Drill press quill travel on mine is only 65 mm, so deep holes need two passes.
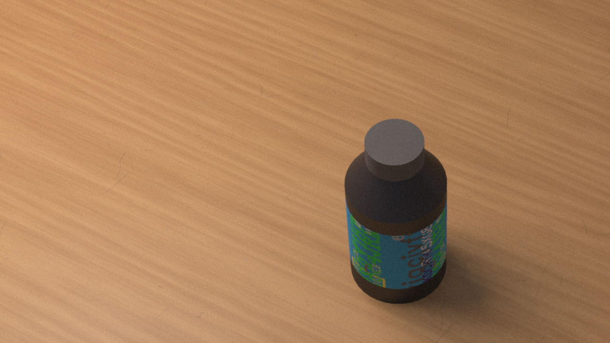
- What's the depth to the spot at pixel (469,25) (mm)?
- The distance from the camera to the spot at pixel (469,25) is 947 mm.
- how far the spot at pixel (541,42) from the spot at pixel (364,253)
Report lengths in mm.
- From the spot at pixel (541,42) to the spot at pixel (364,253) it is 216 mm.
